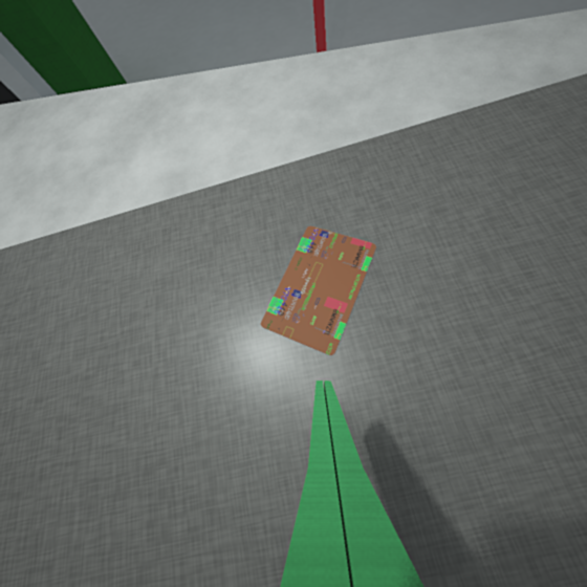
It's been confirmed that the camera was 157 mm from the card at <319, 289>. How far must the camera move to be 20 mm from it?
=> It works out to 137 mm.
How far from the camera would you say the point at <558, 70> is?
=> Depth: 190 mm.
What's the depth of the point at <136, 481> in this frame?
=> The depth is 136 mm.
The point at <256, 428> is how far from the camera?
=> That's 136 mm.
